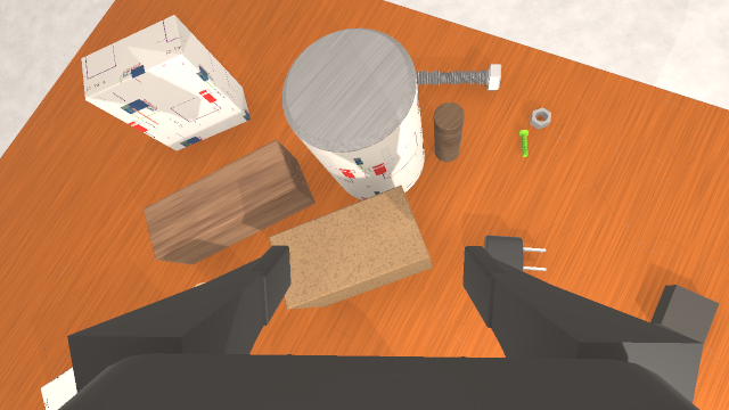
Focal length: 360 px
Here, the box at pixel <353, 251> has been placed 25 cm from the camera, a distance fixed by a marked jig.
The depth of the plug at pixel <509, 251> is 29 cm.
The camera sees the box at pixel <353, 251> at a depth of 25 cm.
